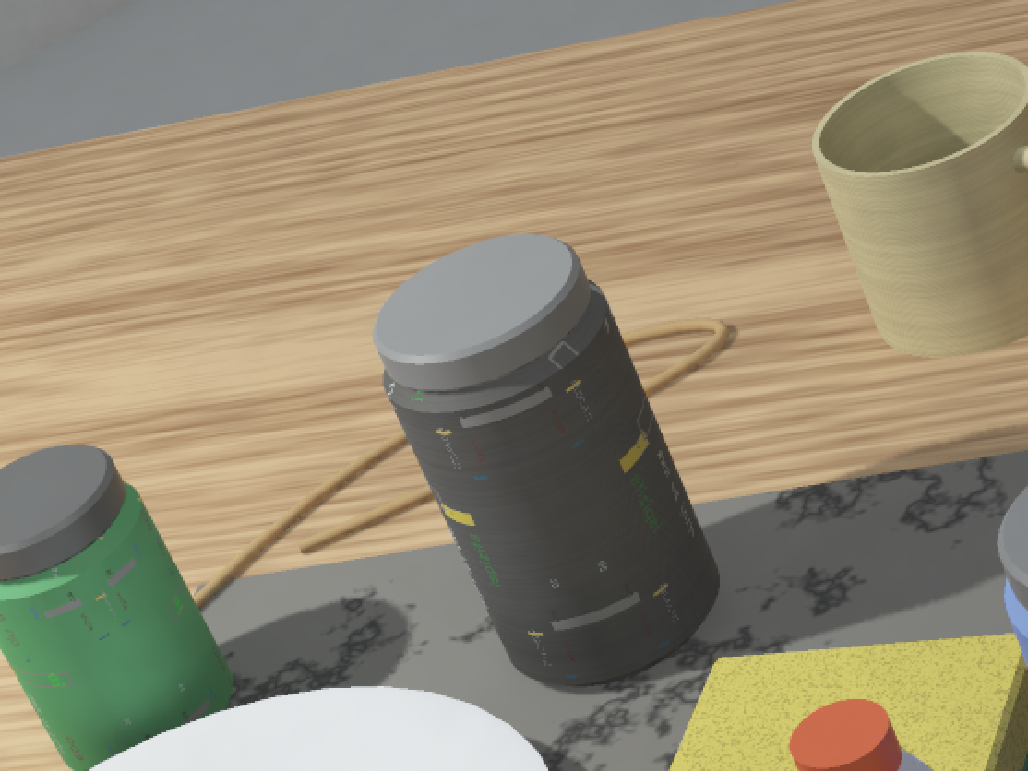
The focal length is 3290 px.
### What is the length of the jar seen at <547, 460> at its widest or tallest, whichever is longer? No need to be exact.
about 6 inches

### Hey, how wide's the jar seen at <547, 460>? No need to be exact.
about 3 inches

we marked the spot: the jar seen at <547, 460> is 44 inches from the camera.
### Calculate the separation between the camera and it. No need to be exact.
44 inches

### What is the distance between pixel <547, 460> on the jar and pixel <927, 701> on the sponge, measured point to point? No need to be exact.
about 6 inches

